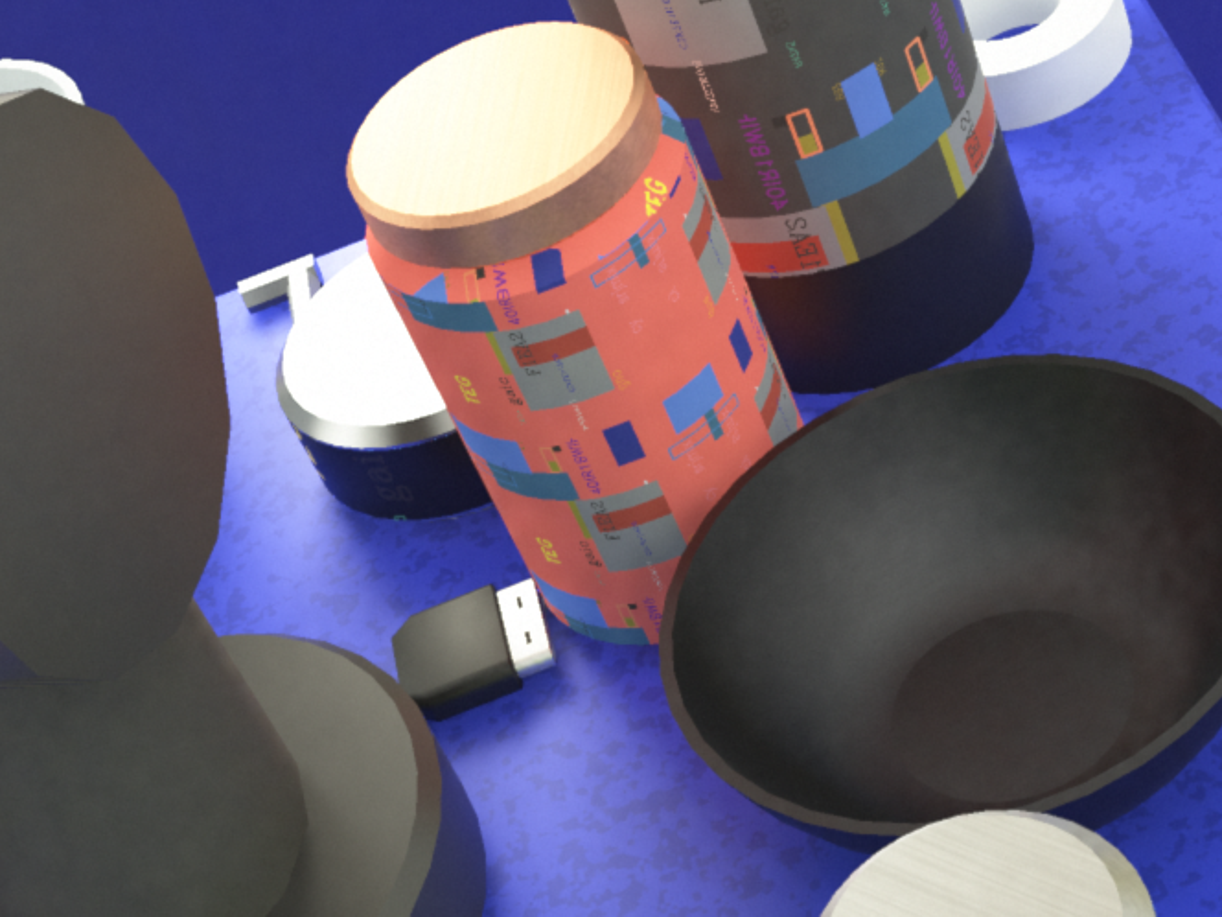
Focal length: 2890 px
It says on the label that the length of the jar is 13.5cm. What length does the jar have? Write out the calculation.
Real span = 13.5 cm (given)
No estimate is needed, so the answer is 13.5 cm.
